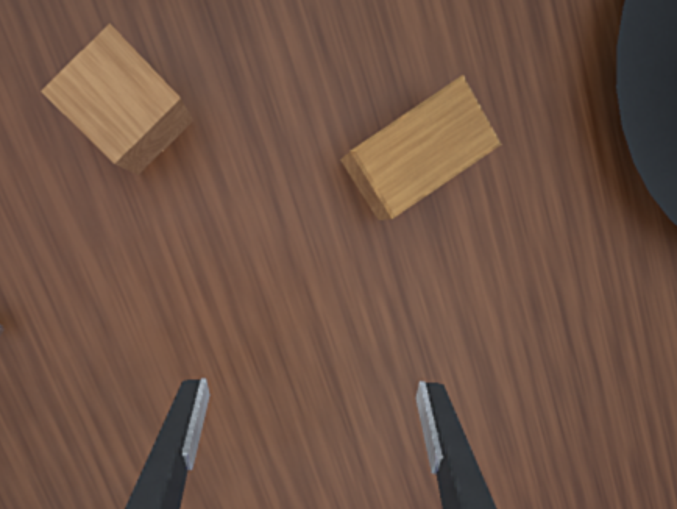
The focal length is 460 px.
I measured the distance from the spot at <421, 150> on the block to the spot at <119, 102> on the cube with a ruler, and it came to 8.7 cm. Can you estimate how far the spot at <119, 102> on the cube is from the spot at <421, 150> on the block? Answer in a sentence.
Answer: Taking depth into account, the spot at <421, 150> on the block and the spot at <119, 102> on the cube are 8.7 cm apart.
